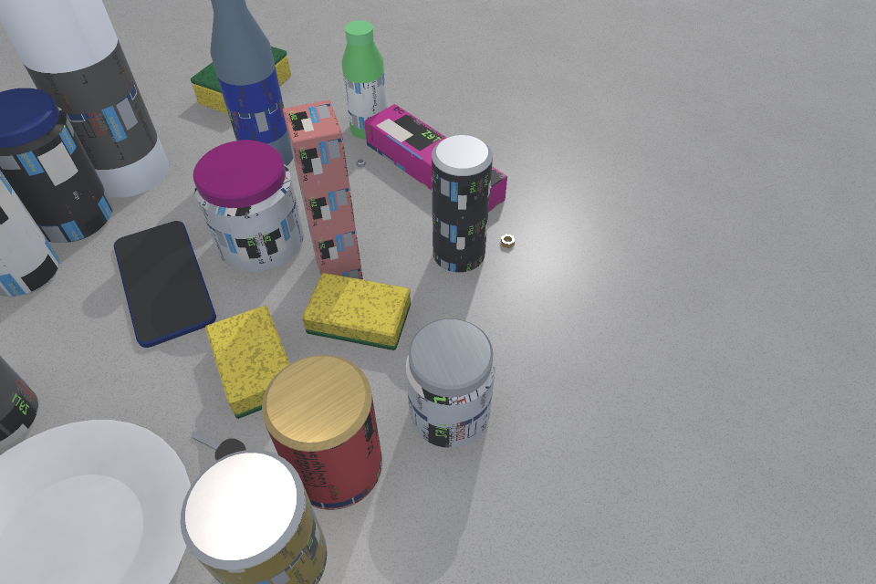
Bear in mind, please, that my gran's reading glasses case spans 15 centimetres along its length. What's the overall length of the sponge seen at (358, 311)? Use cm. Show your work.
Distance ≈ 59.3 cm
Edge pixels: (309, 301), (405, 320)
Apparent size = sqrt((405 - 309)^2 + (320 - 301)^2) = 98 px
Focal length ≈ 650 px
Actual size = distance * apparent size / focal length = 59.3 * 98 / 650 = 8.9 cm
